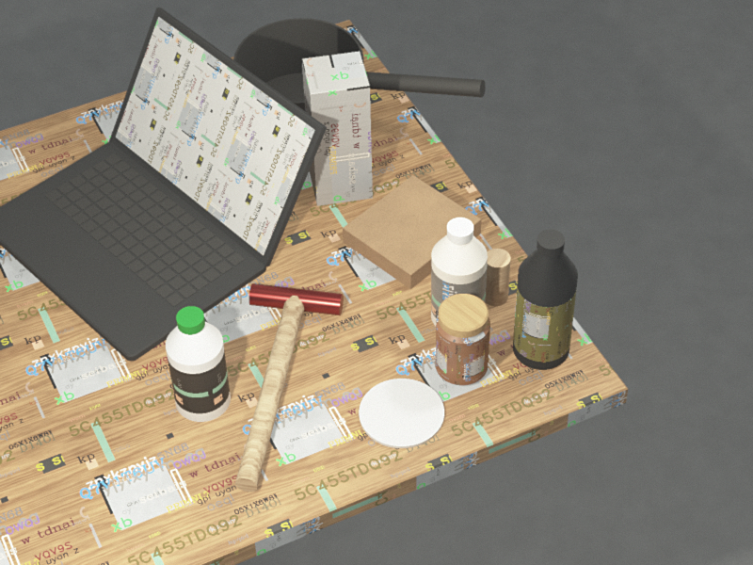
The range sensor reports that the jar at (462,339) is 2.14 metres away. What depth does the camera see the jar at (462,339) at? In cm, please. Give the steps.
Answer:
Depth = 214.0 cm (from the question)
No estimate is needed, so the answer is 214.0 cm.
